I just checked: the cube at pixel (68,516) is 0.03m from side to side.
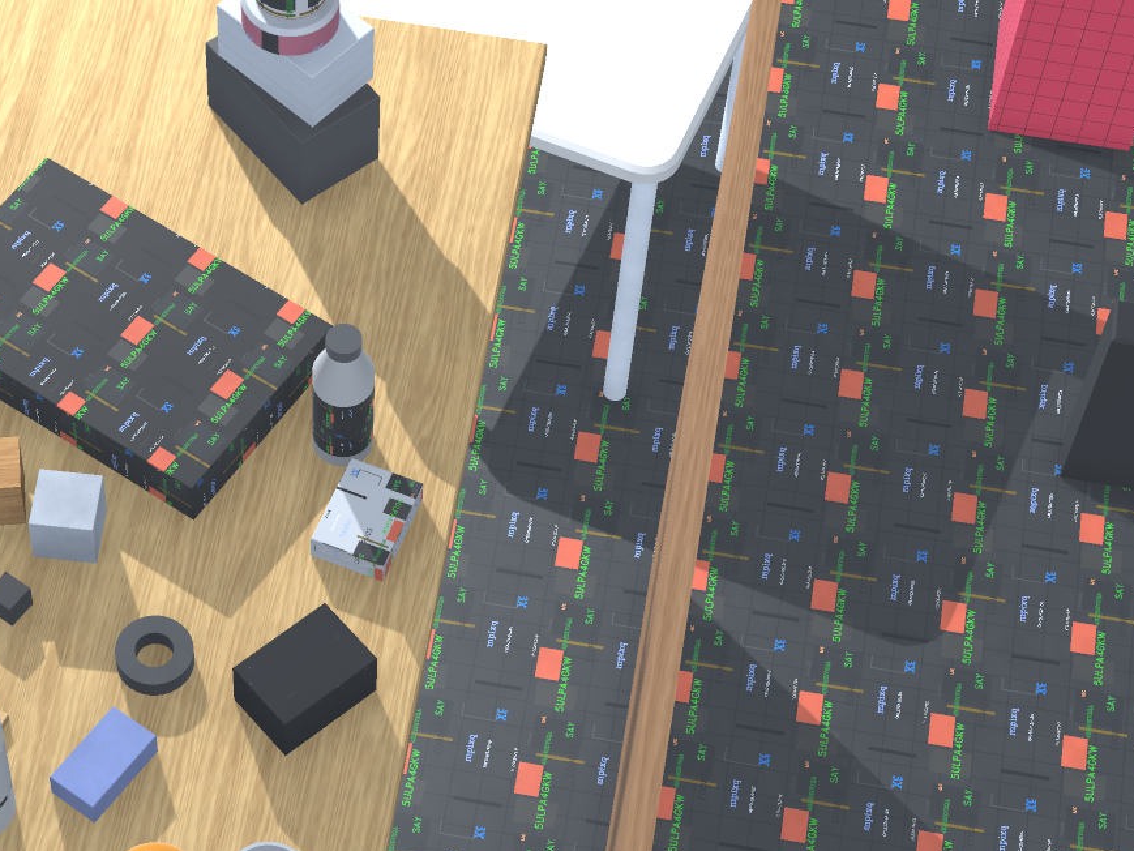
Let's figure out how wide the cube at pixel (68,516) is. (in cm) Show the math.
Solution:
Physical size = 3.0 cm (as stated)
There's nothing to calculate: the width is 3.0 cm.
